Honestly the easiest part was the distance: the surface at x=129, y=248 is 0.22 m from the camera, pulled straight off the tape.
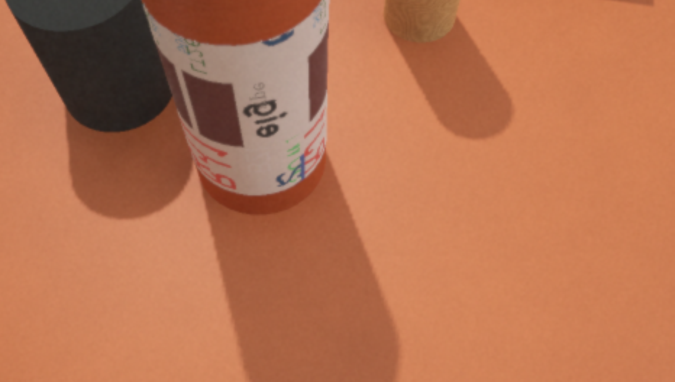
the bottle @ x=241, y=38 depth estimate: 0.15 m
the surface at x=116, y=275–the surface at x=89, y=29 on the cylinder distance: 0.08 m
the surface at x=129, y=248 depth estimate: 0.22 m
